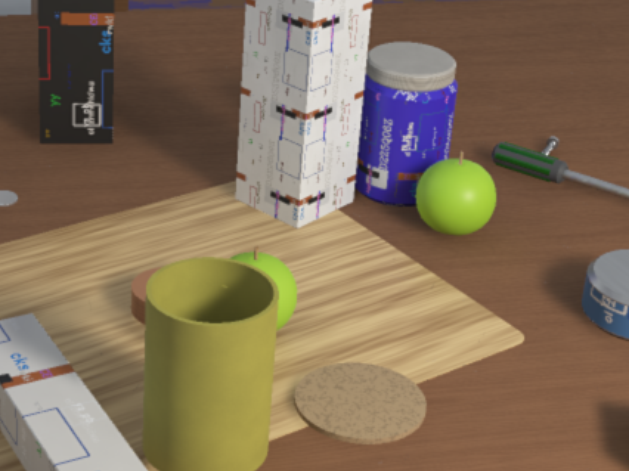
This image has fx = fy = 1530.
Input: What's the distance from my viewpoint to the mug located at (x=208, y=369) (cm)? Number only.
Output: 88.4
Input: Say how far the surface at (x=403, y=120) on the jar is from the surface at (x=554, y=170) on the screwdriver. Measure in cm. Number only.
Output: 16.5
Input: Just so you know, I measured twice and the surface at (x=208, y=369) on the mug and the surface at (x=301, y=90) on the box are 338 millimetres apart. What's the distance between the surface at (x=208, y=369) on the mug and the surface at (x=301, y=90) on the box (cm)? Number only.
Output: 33.8
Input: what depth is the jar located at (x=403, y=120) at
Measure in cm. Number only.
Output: 121.9
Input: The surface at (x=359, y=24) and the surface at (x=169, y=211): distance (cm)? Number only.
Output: 21.4
